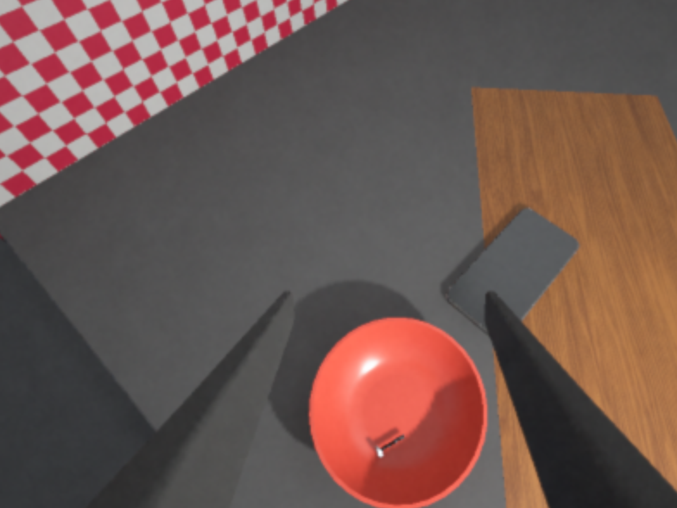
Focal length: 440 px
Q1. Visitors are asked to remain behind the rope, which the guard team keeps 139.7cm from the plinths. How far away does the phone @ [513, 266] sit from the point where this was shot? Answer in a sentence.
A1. Seen from the camera, the phone @ [513, 266] lies at a depth of 46cm.

